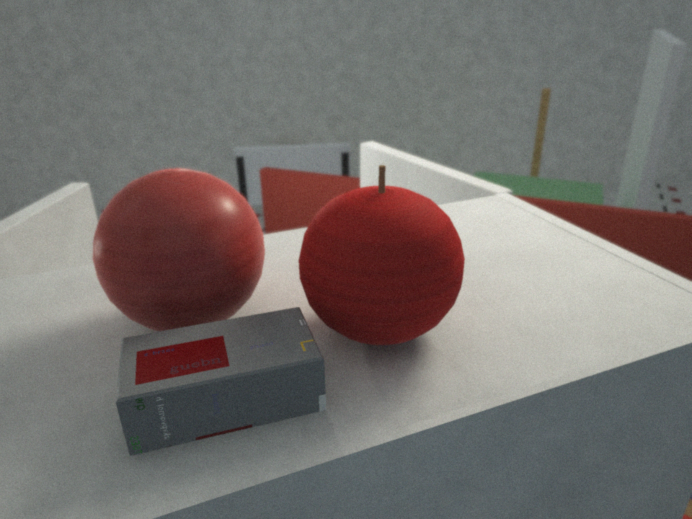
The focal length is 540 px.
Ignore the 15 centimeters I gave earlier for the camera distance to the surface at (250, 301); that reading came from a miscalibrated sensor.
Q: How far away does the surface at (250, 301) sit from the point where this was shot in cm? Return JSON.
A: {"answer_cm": 24.8}
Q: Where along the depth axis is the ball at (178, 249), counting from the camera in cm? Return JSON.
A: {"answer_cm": 18.7}
